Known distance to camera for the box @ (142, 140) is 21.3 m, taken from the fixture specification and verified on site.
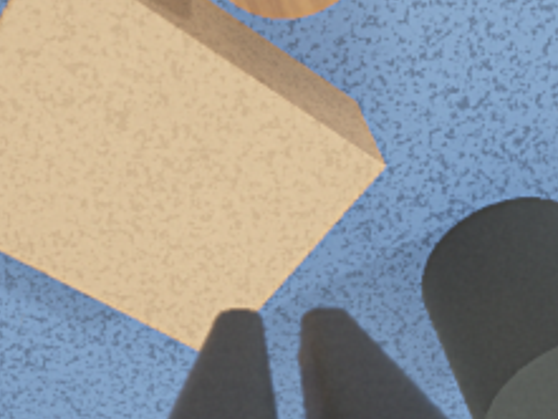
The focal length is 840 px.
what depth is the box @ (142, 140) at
I think there's been a mix-up: it looks like 21.3 centimetres, not 21.3 m.
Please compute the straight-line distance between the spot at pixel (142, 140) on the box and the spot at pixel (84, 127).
I get 1.5 centimetres.
